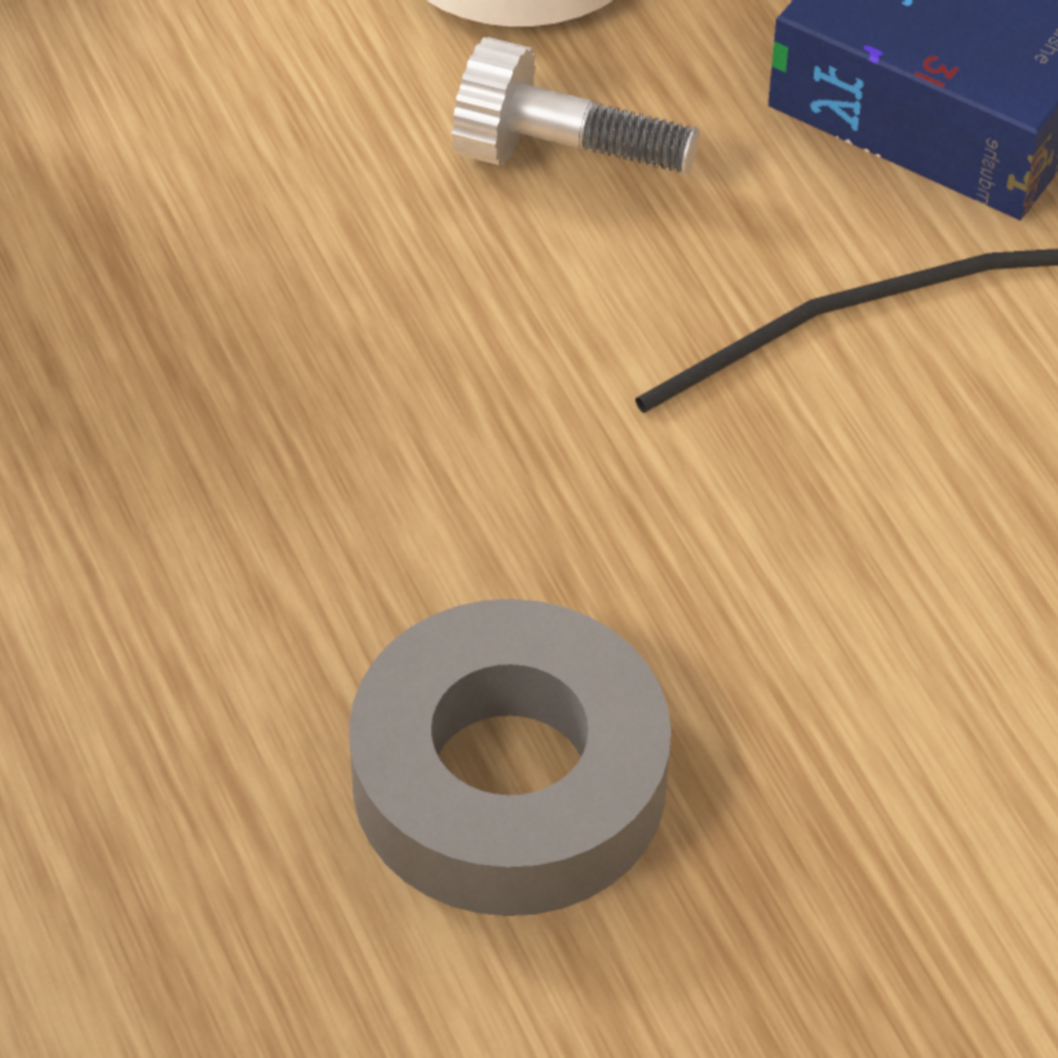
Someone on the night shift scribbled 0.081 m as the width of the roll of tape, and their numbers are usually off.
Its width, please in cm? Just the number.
6.4
